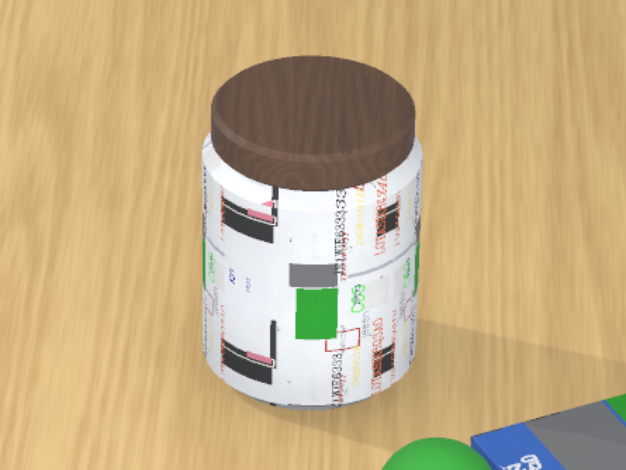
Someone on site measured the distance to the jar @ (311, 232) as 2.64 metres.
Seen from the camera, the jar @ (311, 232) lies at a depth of 2.64 metres.
